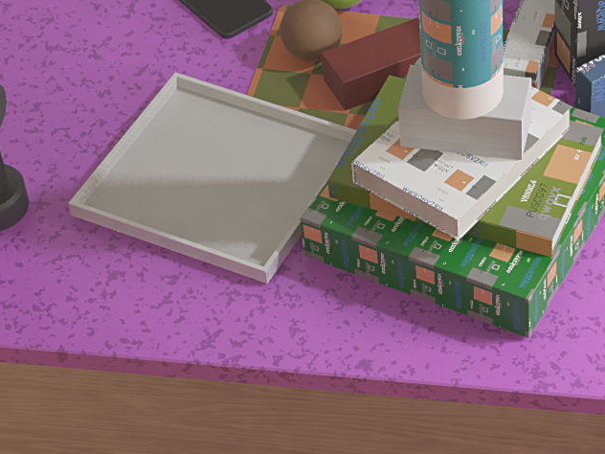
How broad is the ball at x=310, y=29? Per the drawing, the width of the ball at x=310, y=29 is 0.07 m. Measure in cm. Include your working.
True size = 7.0 cm (your figure)
There's nothing to calculate: the width is 7.0 cm.
